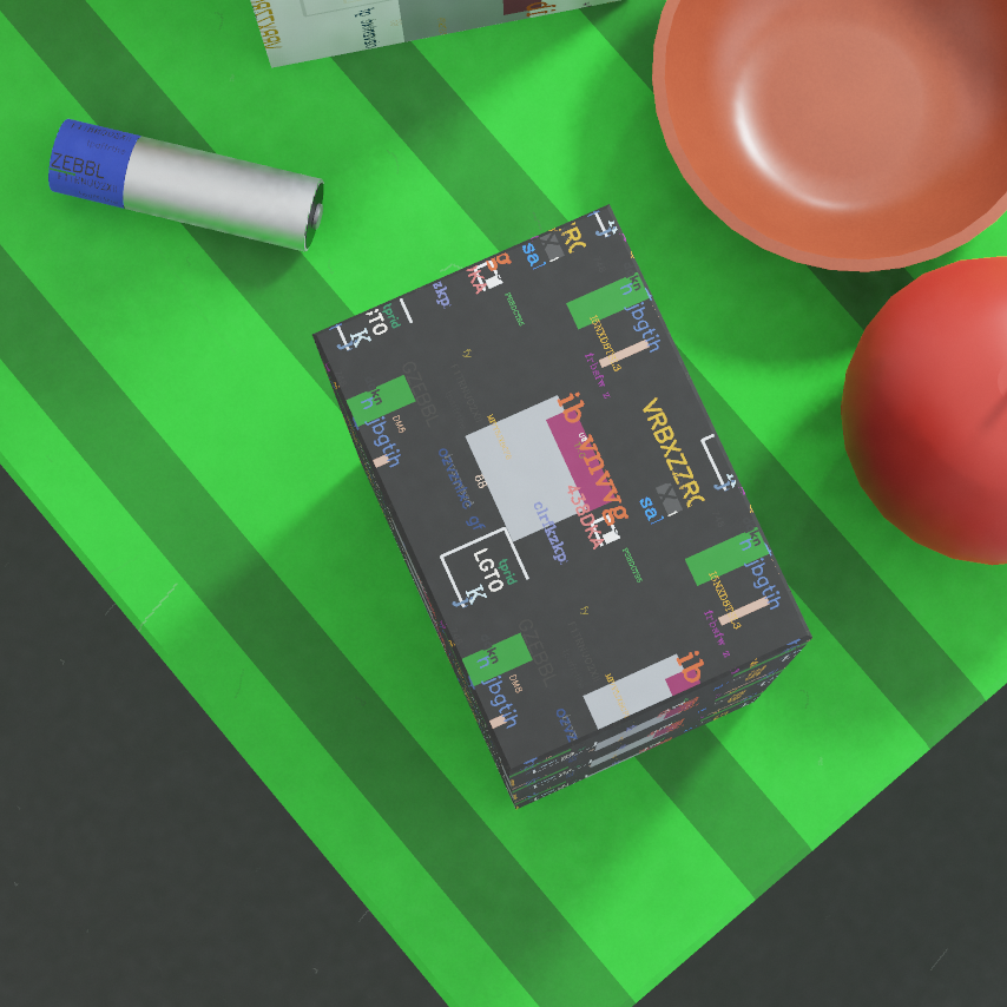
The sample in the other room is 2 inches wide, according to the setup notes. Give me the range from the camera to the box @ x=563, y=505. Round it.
The camera is separated from the box @ x=563, y=505 by 20 inches.
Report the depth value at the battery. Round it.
The battery has a depth from the camera of 26 inches.
